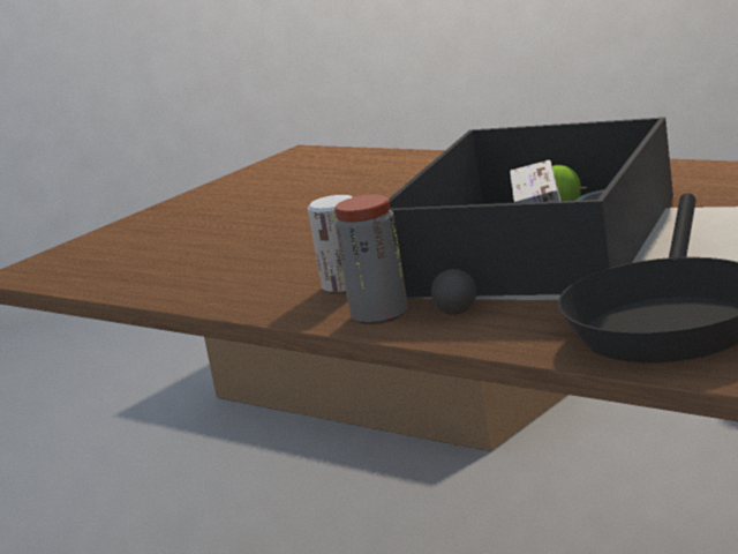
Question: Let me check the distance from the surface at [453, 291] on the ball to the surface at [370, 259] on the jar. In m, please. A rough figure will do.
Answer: 0.1 m

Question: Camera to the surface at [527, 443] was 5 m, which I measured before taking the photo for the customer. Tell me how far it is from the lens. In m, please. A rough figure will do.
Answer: 5 m

